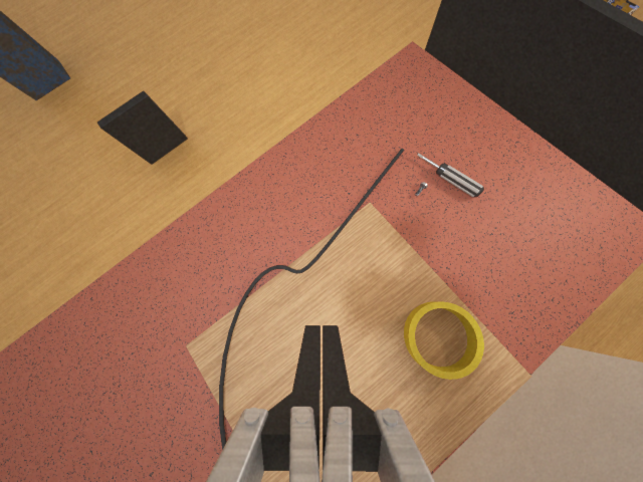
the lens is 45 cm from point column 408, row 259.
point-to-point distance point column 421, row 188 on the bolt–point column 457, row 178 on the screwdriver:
7 cm
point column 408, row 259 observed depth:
45 cm
